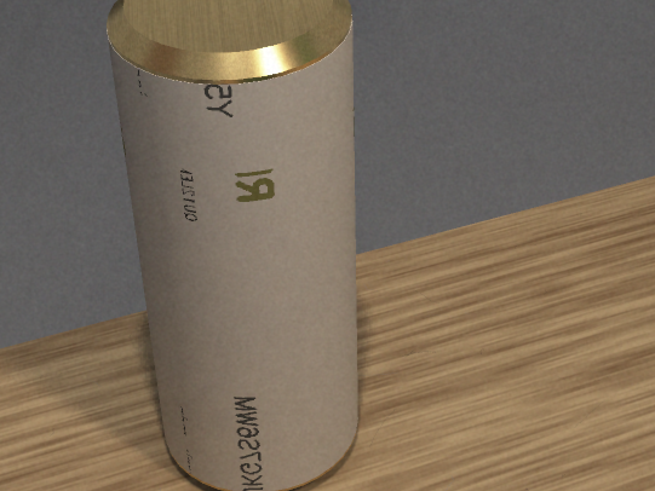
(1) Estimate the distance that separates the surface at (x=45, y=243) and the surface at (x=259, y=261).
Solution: about 50.1 inches
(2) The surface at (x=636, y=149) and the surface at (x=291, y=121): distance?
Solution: about 56.3 inches
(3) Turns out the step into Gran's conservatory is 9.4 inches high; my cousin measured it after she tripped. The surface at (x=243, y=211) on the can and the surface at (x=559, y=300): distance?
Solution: about 6 inches
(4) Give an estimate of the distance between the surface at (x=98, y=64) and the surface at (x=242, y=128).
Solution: about 63.1 inches
